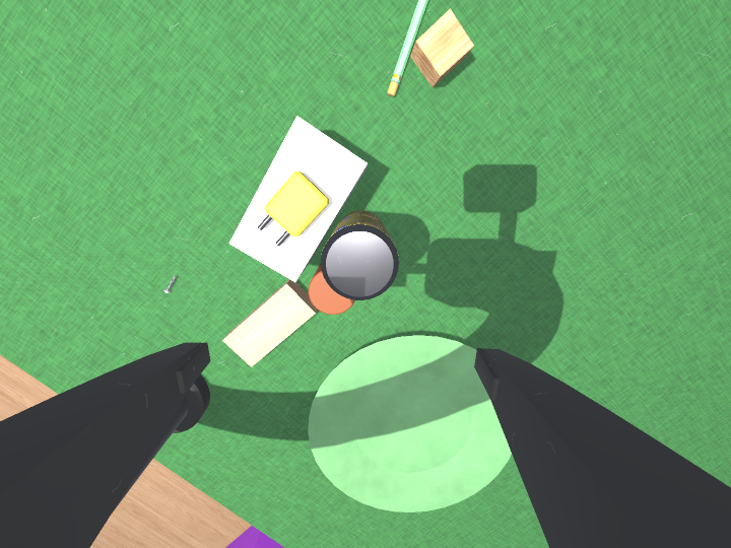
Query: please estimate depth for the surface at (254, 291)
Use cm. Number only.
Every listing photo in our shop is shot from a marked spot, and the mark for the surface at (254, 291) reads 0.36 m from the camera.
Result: 36
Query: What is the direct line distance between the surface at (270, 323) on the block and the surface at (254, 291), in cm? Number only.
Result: 4.3
